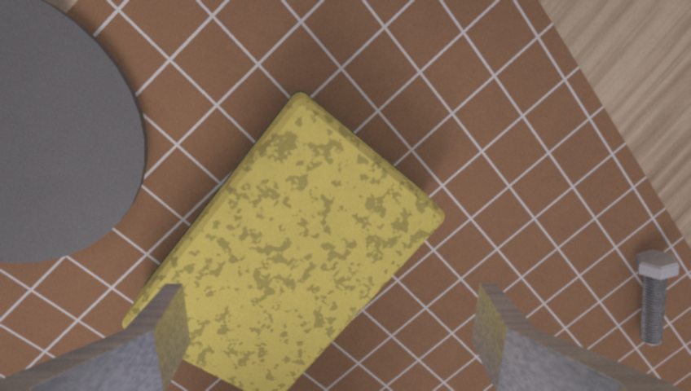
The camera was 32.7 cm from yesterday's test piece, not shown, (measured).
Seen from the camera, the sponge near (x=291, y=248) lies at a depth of 14.9 cm.
